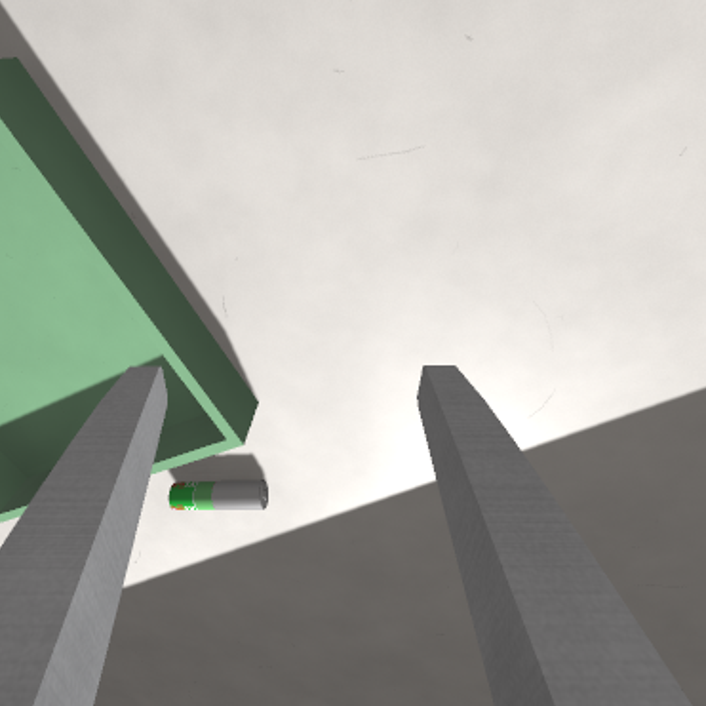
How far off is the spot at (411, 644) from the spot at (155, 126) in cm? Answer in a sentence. A straight line from the spot at (155, 126) to the spot at (411, 644) would be 41.8 centimetres long.
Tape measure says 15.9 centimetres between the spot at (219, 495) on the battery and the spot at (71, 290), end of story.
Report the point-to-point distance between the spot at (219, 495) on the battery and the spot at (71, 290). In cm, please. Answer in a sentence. Going straight from the spot at (219, 495) on the battery to the spot at (71, 290) covers 15.9 centimetres.
